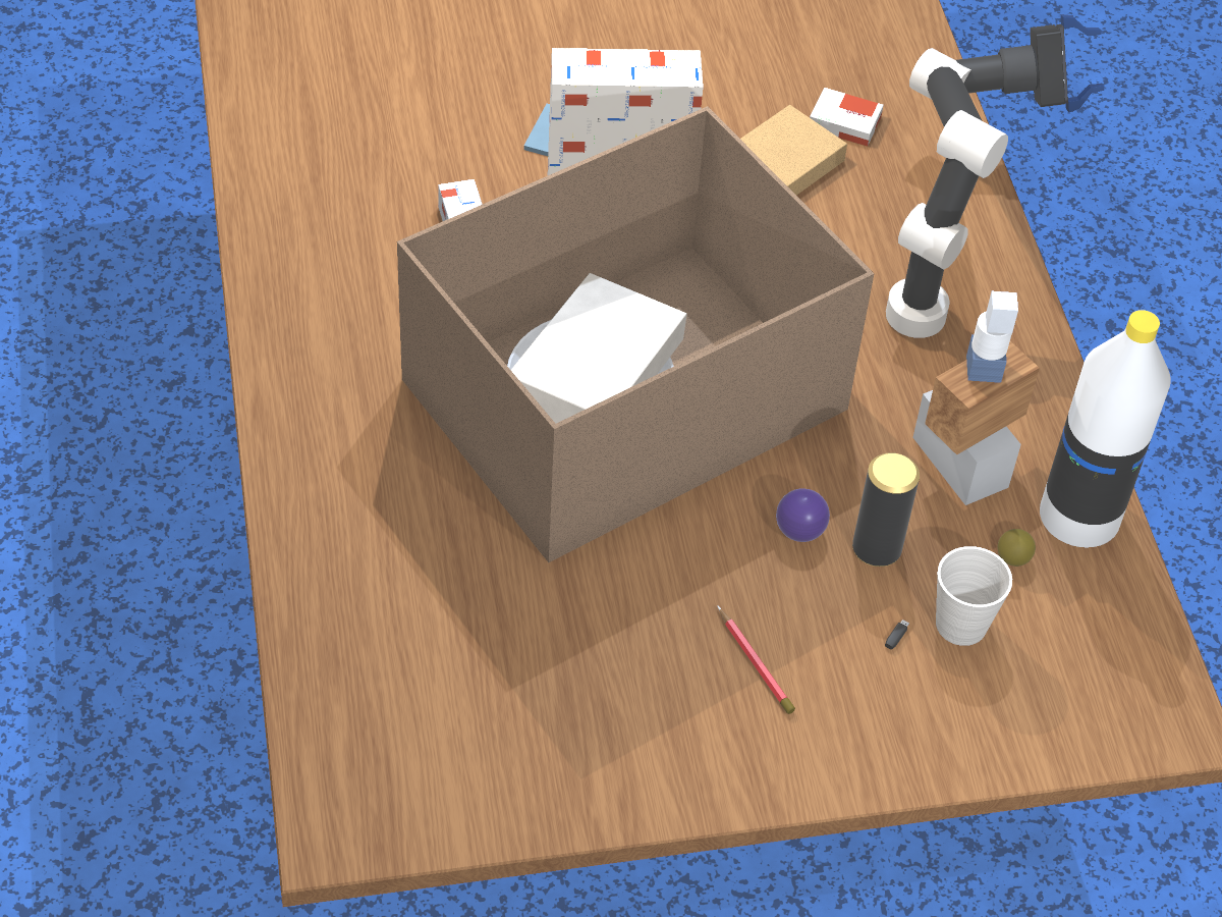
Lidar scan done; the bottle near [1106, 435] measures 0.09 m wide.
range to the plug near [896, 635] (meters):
2.51
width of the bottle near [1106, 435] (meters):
0.09
